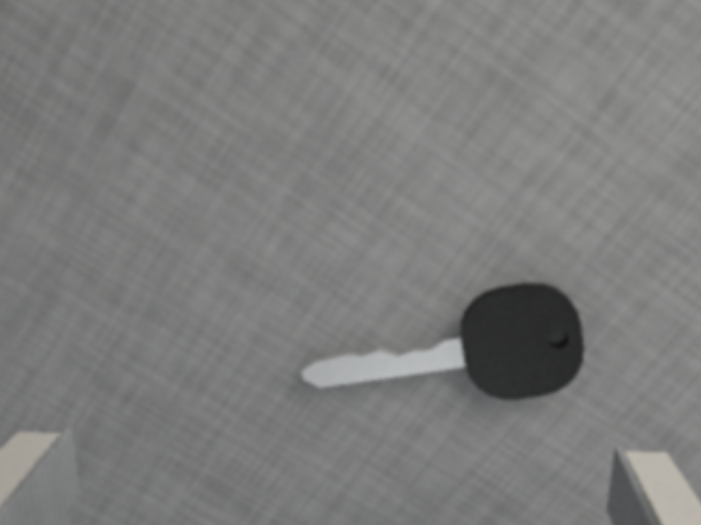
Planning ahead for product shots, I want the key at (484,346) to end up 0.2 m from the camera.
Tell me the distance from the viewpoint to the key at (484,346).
0.141 m.
